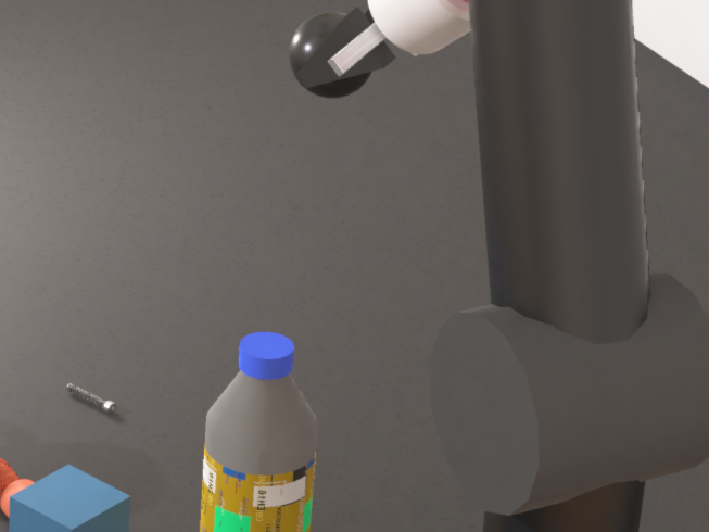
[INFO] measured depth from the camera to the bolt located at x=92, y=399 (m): 1.89
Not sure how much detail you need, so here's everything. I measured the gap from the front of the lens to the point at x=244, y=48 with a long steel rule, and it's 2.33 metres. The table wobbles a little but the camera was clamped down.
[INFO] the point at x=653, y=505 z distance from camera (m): 1.79
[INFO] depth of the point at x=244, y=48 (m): 2.33
